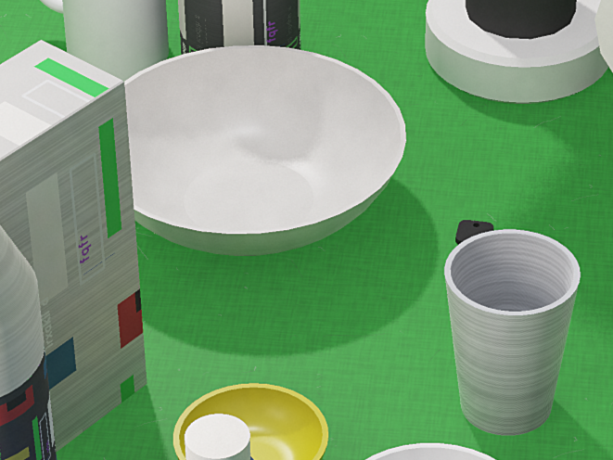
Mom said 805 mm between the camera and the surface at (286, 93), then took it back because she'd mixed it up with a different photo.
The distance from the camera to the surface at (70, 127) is 1198 mm.
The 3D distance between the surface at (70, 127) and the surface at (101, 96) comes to 23 mm.
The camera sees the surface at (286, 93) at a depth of 1509 mm.
